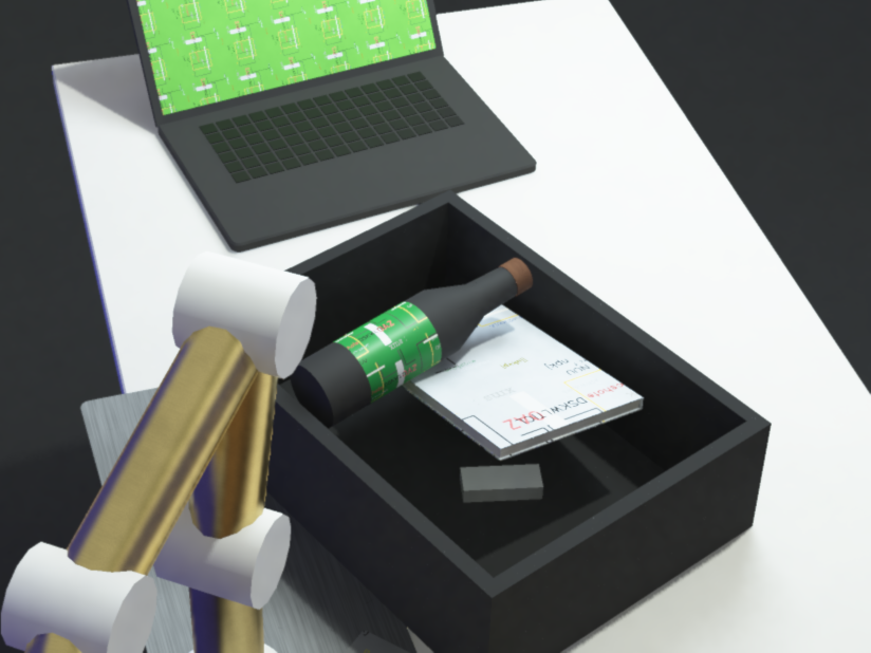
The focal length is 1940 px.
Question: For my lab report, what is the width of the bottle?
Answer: Somewhere near 0.06 m.

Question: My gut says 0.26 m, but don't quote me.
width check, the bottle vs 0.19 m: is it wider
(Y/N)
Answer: N

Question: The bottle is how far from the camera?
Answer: About 1.61 m.

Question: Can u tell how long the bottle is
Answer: 0.24 m end to end.

